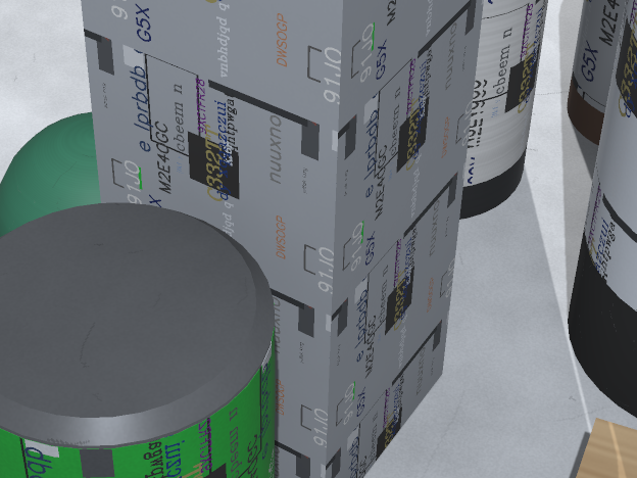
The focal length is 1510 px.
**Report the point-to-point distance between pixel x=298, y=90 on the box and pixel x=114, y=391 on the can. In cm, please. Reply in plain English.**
7.5cm or so.

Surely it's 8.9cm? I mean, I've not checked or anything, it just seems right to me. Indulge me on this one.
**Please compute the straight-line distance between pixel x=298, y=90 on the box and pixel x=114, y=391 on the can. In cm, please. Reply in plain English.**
roughly 7.5cm

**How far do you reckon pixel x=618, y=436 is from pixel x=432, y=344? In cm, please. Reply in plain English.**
The distance is about 6cm.

